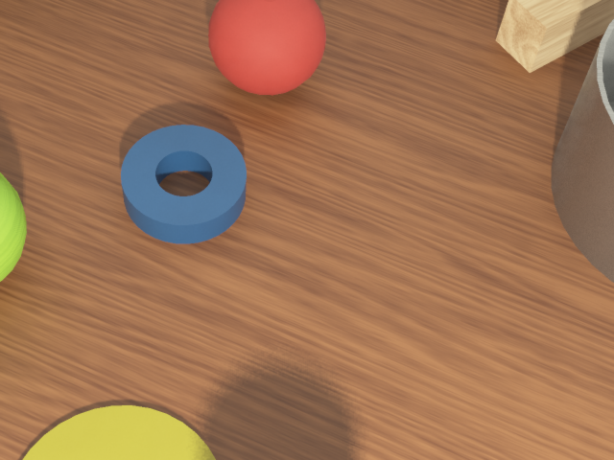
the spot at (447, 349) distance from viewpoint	52.8 centimetres
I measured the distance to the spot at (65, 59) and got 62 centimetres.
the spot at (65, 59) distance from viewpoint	62 centimetres
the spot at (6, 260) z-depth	49.5 centimetres
